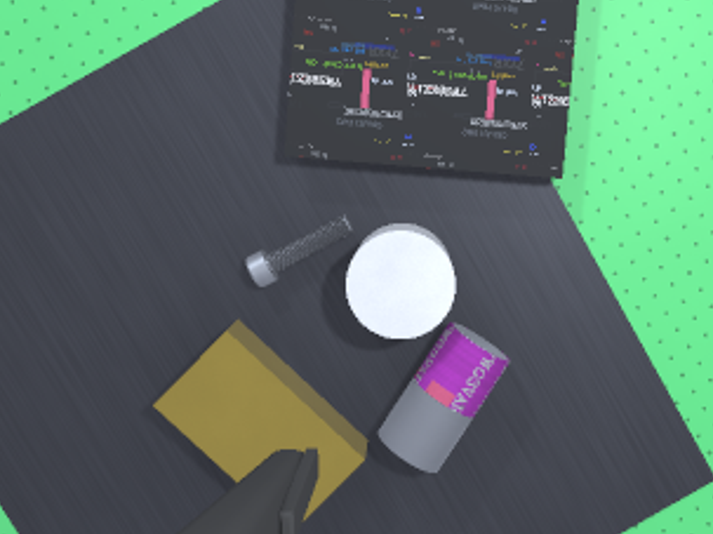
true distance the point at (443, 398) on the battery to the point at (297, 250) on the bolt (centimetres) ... 9.4
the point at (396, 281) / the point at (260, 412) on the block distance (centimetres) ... 8.6
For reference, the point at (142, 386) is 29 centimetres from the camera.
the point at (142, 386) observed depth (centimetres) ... 29
